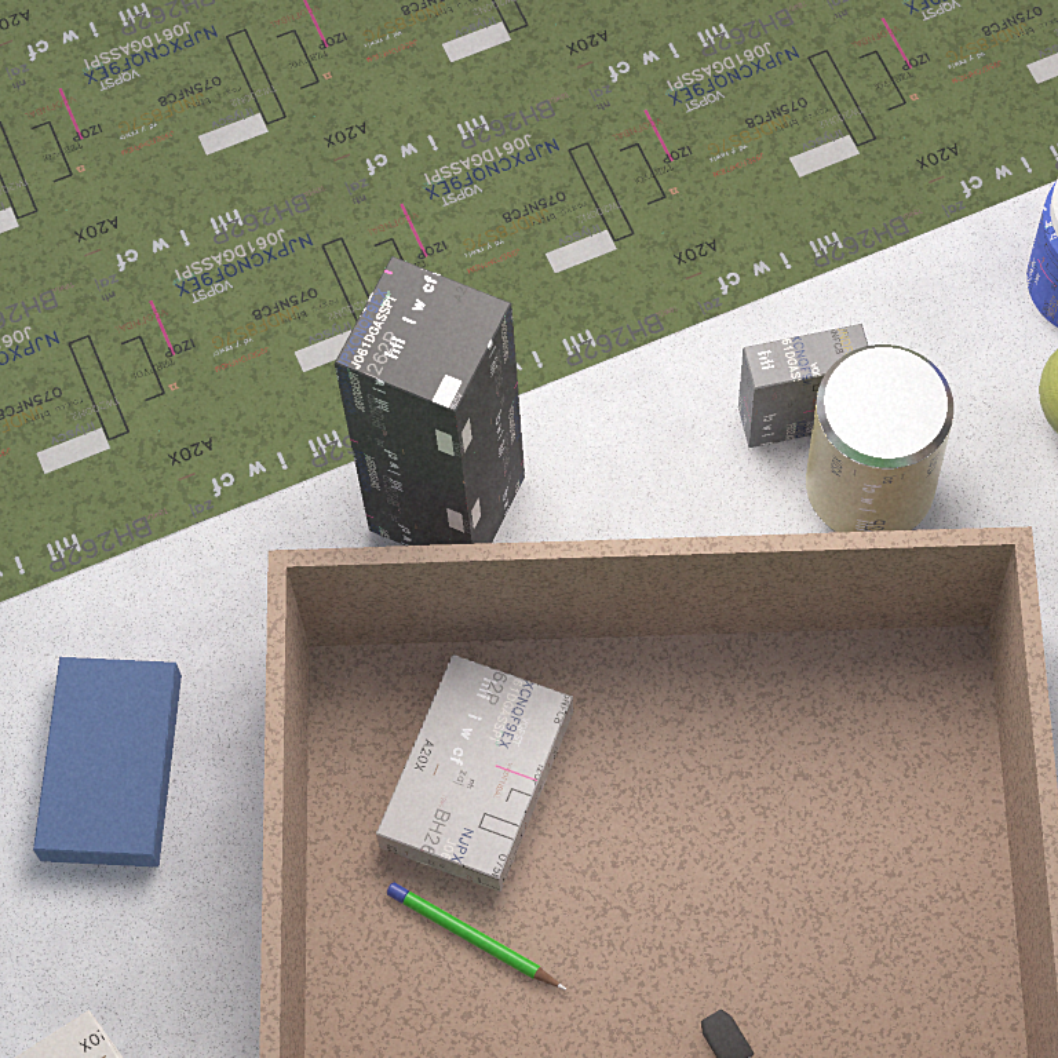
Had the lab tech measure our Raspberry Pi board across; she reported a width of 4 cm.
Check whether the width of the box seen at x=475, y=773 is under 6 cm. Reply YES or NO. NO
